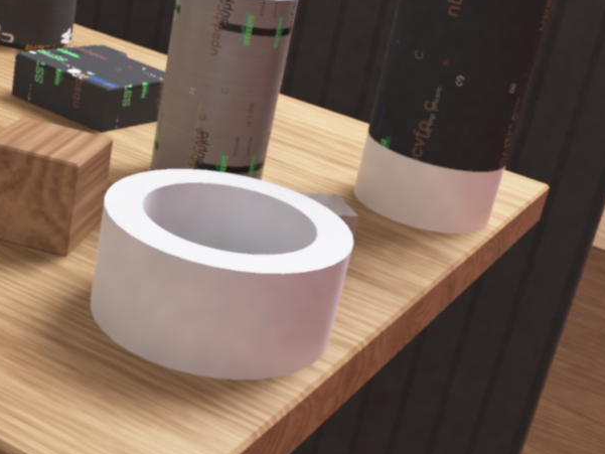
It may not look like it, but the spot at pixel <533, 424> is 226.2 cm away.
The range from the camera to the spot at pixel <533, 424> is 226.2 cm.
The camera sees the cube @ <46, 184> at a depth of 46.6 cm.
